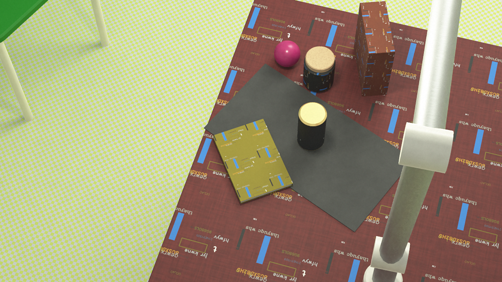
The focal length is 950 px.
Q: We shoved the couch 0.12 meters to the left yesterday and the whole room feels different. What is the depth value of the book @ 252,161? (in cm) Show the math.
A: Physical size: about 13.3 cm
Edge pixels: (227, 171), (277, 150)
Size in the image = sqrt((277 - 227)^2 + (171 - 150)^2) = 54 px
Depth = focal length * physical size / size in the image = 950 * 13.3 / 54 = 234.0 cm
